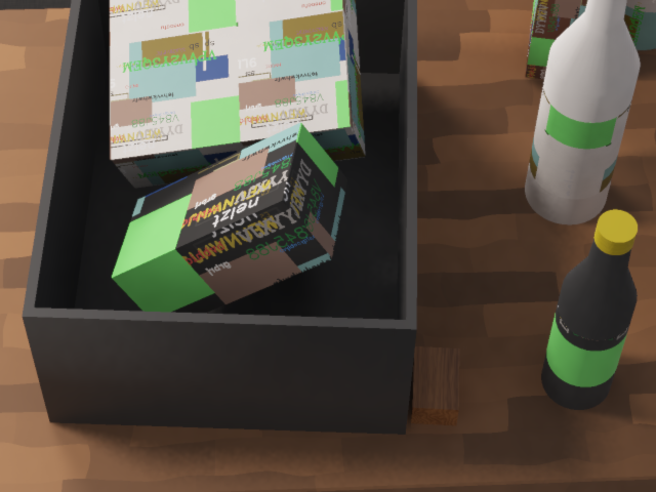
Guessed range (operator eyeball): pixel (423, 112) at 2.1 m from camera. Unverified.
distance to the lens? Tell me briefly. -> Around 1.61 m.
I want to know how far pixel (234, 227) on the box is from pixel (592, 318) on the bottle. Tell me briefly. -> roughly 0.29 m
